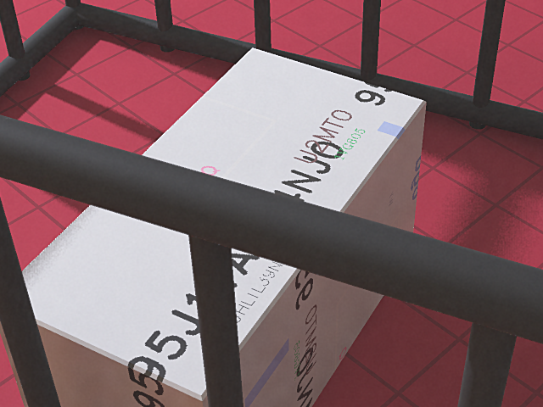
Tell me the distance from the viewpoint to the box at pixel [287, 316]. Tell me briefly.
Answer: Close to 258 mm.
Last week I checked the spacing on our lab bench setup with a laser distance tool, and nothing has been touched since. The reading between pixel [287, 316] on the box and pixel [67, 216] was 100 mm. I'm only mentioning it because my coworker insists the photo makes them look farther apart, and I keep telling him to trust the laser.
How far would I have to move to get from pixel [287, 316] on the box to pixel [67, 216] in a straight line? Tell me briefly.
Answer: That's given as 100 mm.
